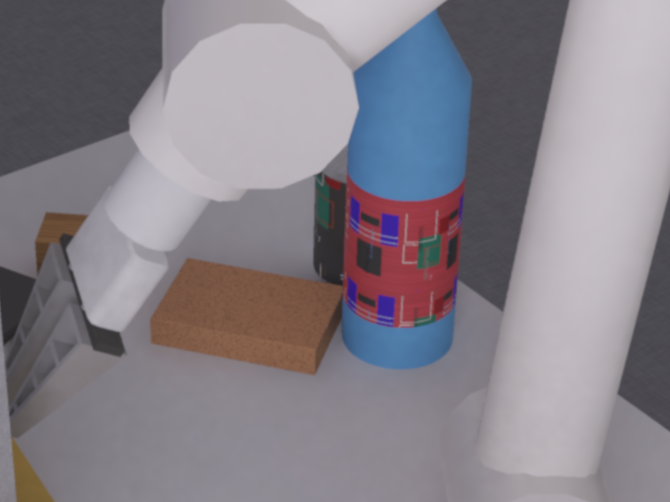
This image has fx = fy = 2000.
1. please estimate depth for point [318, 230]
1615 mm.
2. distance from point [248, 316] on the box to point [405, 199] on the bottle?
178 mm.
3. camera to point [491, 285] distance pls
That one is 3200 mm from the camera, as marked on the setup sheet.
3200 mm.
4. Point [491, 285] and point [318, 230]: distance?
1513 mm.
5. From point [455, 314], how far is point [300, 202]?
215 mm.
